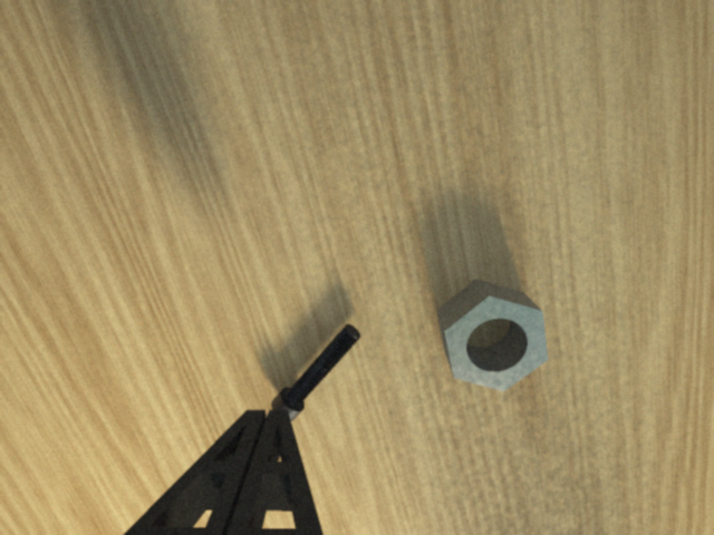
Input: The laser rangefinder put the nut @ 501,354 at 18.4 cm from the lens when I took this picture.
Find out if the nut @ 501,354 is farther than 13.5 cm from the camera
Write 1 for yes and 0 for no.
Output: 1
